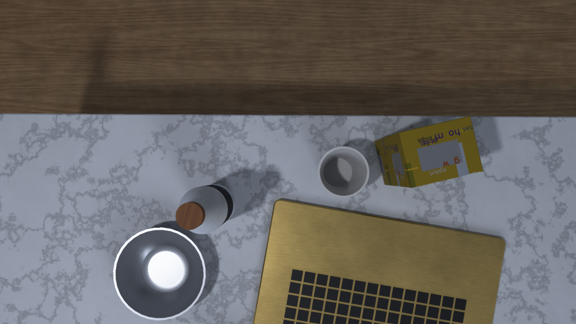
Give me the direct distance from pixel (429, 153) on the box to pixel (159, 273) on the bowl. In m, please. approx 0.436 m
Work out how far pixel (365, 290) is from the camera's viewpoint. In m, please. Roughly 0.805 m from the viewpoint.
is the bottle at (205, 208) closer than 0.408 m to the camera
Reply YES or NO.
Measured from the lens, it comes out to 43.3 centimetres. NO
